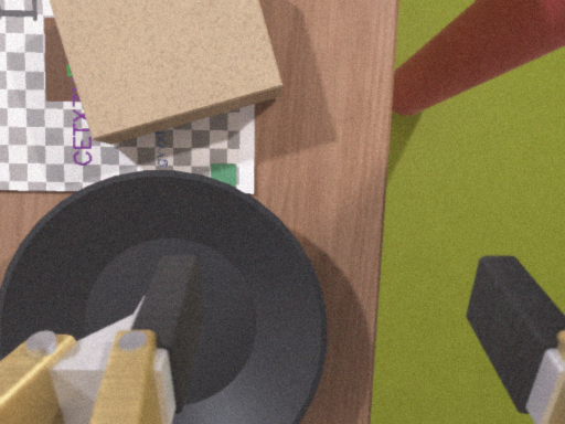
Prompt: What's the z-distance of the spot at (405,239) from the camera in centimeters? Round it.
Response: around 89 centimetres

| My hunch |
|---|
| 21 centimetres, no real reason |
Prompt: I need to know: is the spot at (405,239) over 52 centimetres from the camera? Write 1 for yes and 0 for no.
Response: 1

